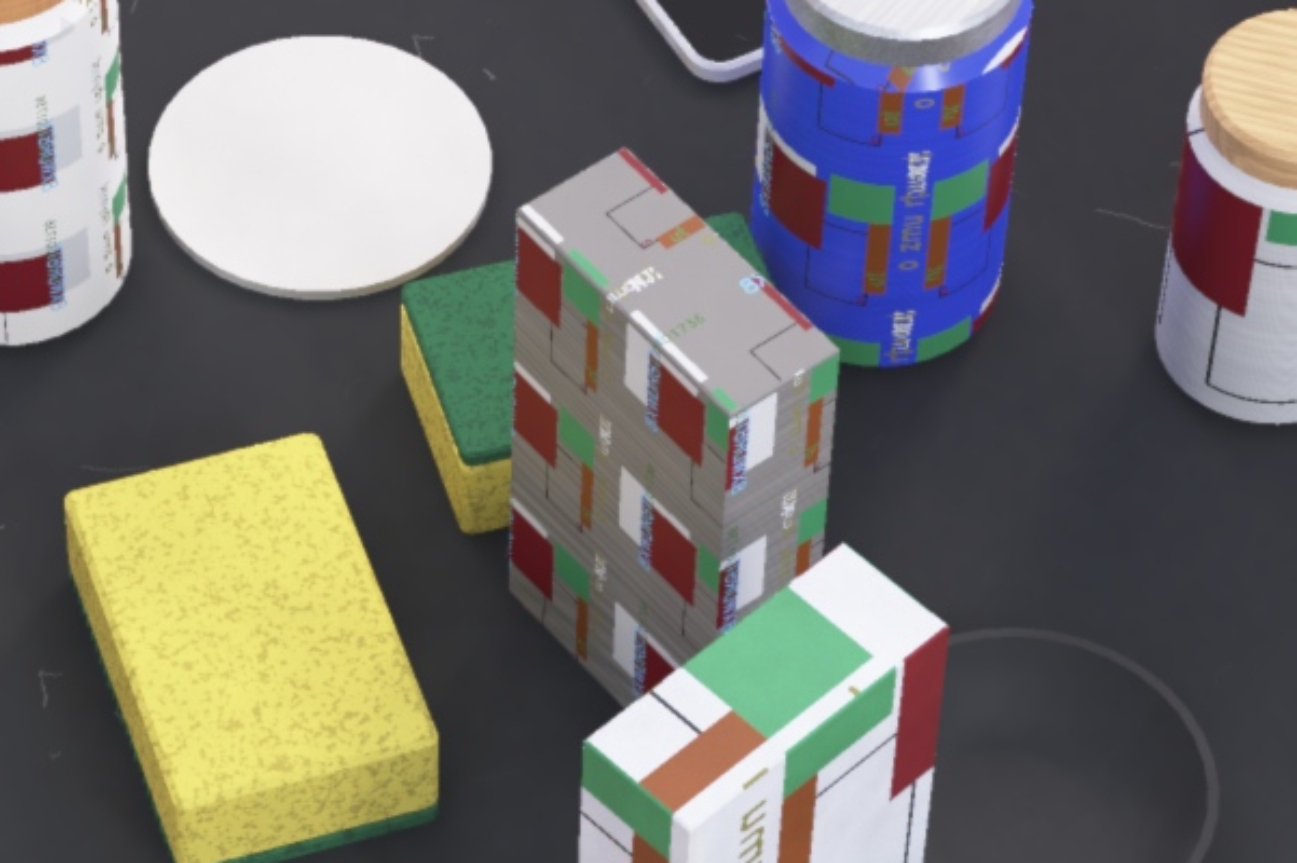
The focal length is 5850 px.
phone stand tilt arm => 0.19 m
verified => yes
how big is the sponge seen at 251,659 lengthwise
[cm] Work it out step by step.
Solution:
Depth ≈ 161.2 cm
Edge pixels: (185, 464), (322, 848)
Apparent span = √((322 − 185)² + (848 − 464)²) = 408 px
Real span = depth × apparent span ÷ focal length = 161.2 × 408 ÷ 5850 = 11.2 cm
